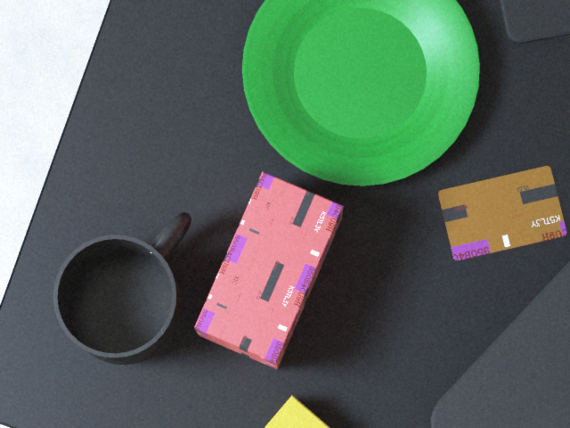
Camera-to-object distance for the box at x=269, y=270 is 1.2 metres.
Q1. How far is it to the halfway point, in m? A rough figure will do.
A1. 0.6 metres

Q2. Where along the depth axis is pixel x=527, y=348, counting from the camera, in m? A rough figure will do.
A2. 1.2 metres

